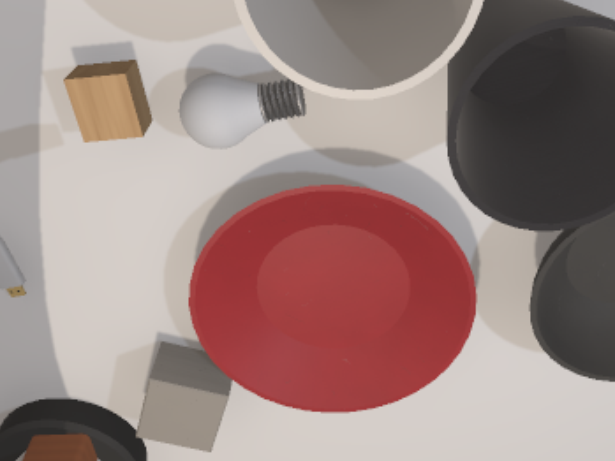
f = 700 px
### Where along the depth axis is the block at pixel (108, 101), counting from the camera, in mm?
About 302mm from the camera.

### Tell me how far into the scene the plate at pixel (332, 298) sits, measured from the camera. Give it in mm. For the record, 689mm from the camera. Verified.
689mm, going by the figure you gave.

